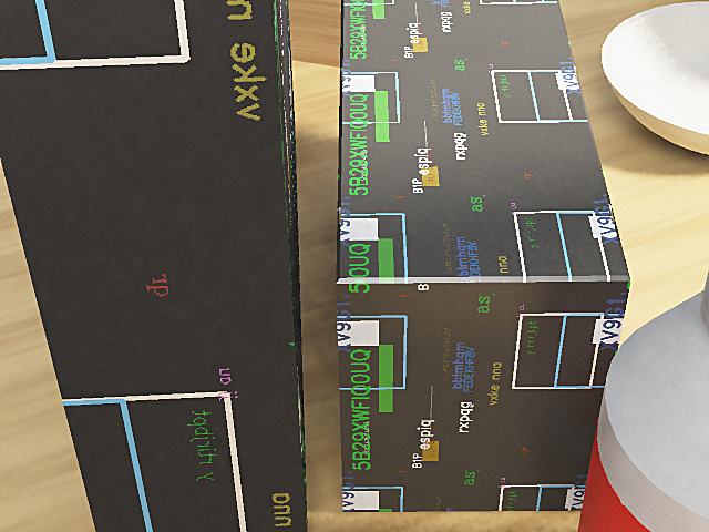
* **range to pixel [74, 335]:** 23 cm
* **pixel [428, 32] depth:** 31 cm
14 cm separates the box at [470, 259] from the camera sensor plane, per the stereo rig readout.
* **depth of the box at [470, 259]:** 14 cm
